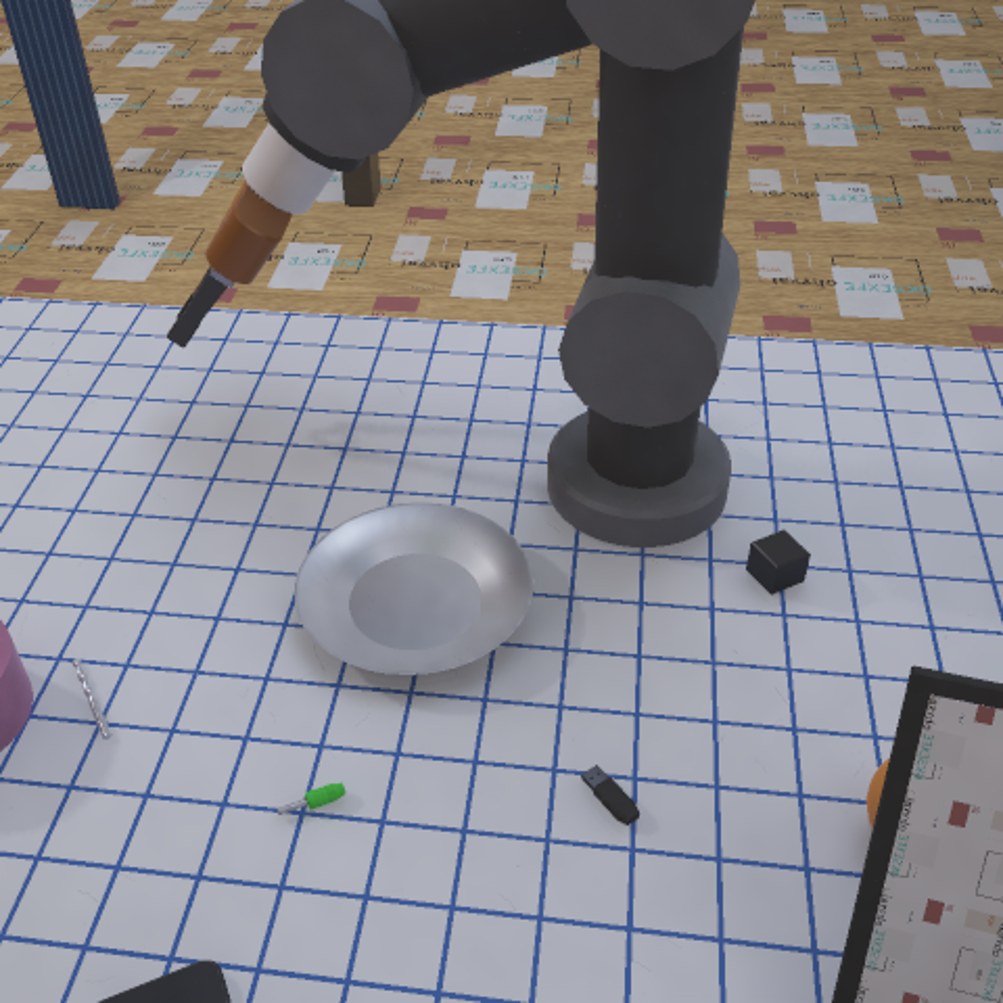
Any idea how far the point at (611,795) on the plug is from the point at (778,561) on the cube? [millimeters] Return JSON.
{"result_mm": 211}
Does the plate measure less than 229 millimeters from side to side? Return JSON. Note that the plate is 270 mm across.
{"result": false}
